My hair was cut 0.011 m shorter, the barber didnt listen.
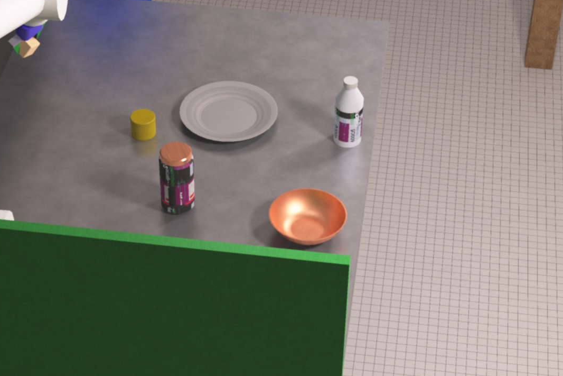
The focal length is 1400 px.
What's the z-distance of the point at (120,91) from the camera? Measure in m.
3.2
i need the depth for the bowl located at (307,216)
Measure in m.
2.89
